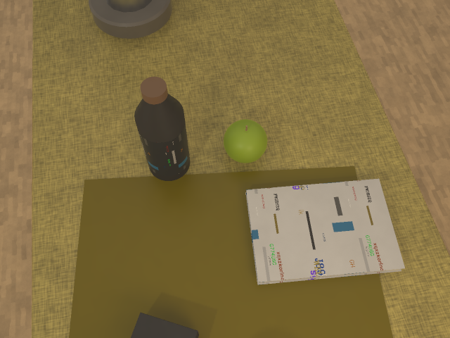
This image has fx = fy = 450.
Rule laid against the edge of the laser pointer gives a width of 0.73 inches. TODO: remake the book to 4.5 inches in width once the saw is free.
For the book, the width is 5.2 inches.
